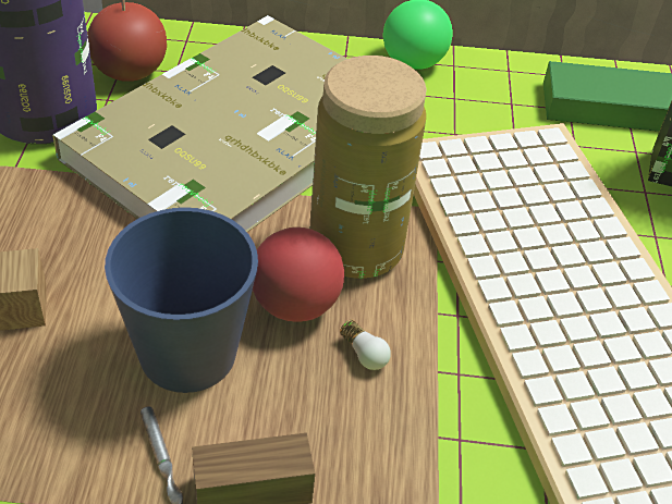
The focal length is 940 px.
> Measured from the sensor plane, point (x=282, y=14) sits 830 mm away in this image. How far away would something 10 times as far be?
8300 mm
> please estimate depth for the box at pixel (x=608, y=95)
about 587 mm
